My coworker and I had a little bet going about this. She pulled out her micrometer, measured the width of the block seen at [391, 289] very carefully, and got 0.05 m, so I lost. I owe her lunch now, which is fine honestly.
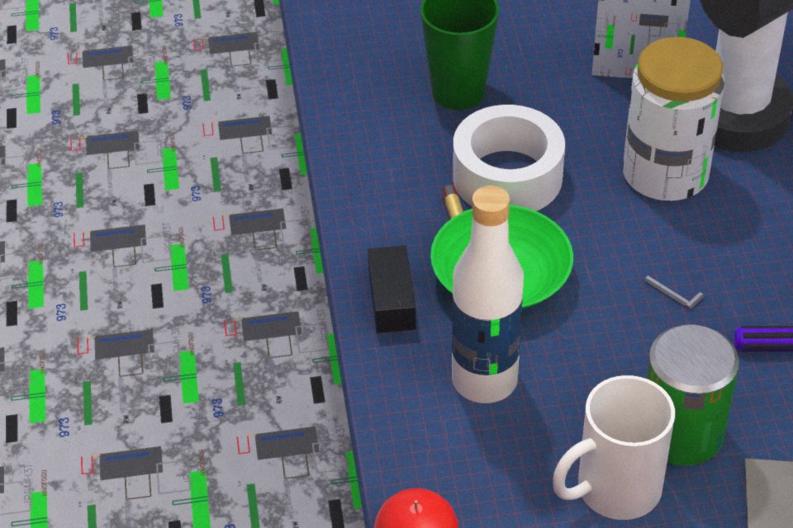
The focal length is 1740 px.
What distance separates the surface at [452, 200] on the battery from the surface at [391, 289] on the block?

I get 0.19 m.

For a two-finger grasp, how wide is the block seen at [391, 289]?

0.05 m wide.

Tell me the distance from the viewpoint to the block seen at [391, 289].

Depth: 2.11 m.

